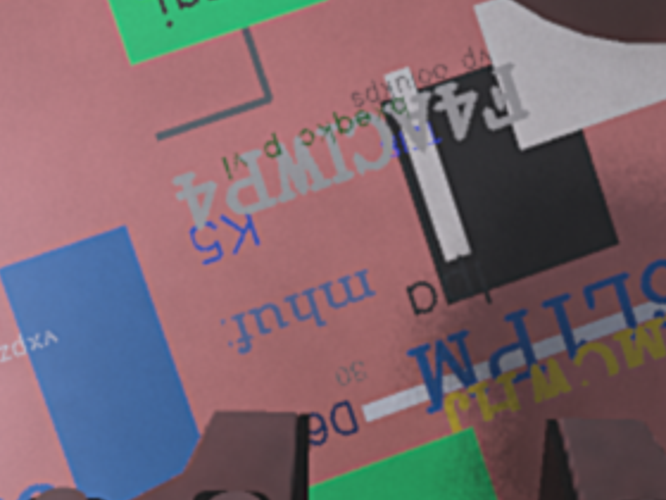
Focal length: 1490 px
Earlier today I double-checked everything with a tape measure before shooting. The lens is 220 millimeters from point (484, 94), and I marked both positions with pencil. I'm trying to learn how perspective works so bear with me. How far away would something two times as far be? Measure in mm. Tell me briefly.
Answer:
It works out to 440 millimeters.
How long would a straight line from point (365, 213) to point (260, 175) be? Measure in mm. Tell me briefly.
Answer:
It comes to 16 millimeters.
